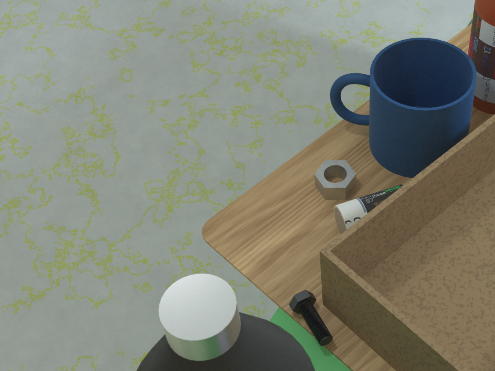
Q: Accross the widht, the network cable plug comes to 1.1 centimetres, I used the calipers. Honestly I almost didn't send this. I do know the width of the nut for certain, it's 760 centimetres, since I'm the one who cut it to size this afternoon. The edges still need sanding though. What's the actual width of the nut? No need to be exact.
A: 760 centimetres can't be right. It looks like about 4 centimetres.
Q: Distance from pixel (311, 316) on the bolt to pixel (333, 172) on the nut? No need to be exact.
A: They're about 15 centimetres apart.
